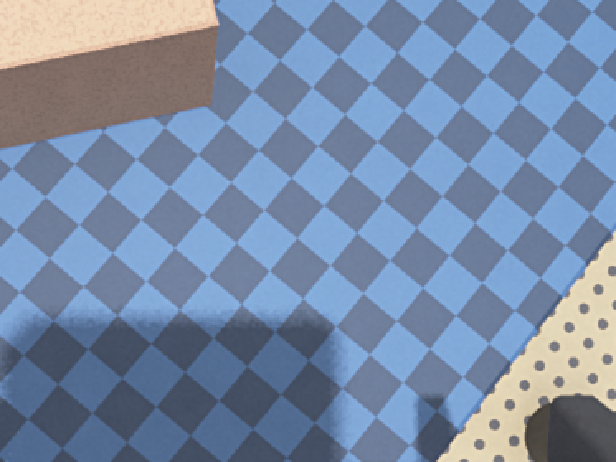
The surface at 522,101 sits 27 cm from the camera.
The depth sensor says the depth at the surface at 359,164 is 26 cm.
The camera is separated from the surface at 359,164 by 26 cm.
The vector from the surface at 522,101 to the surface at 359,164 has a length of 5 cm.
